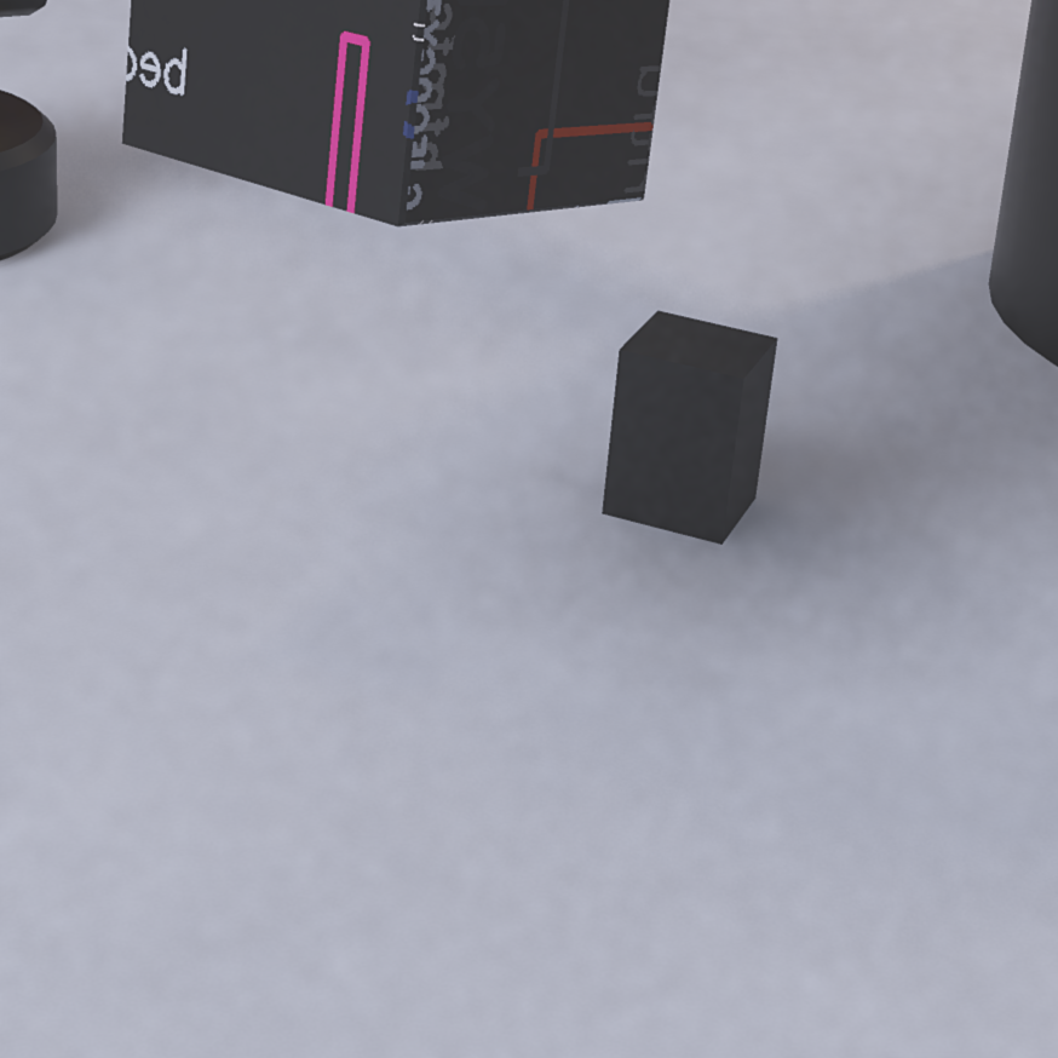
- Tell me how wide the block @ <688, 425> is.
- Roughly 0.041 meters.
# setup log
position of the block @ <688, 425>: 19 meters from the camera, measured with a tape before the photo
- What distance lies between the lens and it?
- 19 meters can't be right. It looks like about 0.574 meters.
